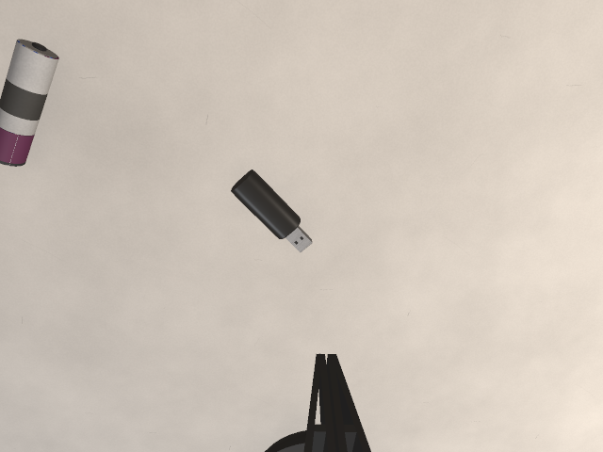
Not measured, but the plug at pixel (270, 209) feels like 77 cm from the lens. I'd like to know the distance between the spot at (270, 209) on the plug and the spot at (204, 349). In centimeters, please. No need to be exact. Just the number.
10
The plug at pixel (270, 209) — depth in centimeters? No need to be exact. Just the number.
18
